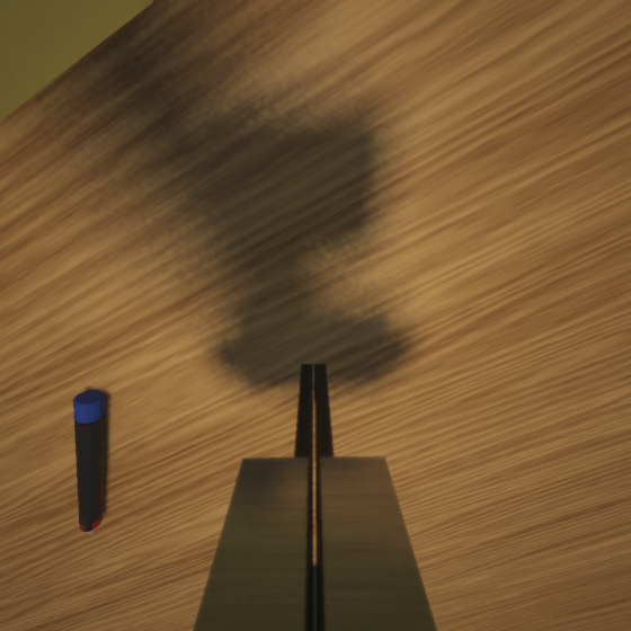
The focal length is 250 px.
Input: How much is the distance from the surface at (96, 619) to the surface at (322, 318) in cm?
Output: 38.4 cm
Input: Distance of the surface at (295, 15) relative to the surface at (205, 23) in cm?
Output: 2.7 cm
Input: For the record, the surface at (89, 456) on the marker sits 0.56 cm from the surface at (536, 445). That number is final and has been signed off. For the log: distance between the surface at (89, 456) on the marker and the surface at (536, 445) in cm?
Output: It looks closer to 27.3 cm, so I'd double-check that 0.56 cm.
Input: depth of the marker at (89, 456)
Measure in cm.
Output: 13.5 cm
